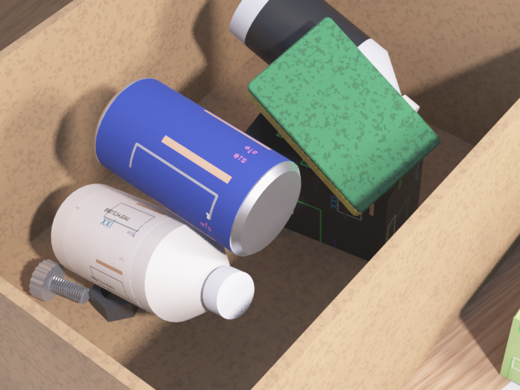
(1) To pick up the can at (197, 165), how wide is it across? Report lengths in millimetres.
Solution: 65 mm
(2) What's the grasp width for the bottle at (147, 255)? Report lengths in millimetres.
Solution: 63 mm
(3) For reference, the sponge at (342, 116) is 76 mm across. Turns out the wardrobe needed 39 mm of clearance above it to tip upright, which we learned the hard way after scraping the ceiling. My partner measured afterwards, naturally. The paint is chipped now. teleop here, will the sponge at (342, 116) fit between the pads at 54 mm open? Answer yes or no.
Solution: no
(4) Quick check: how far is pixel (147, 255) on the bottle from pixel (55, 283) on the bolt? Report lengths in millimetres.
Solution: 127 mm
